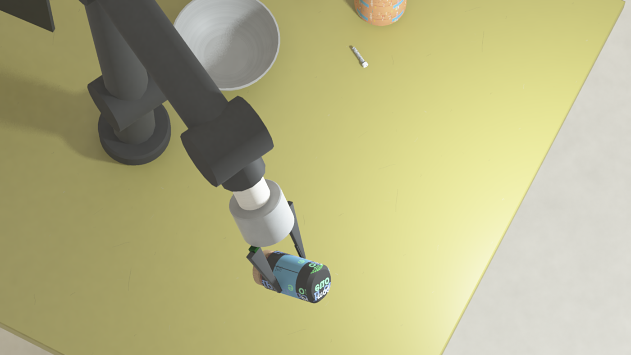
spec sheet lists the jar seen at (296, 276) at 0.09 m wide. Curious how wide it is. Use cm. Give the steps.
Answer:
Physical size ≈ 9.0 cm, as given
So the width is 9.0 cm.
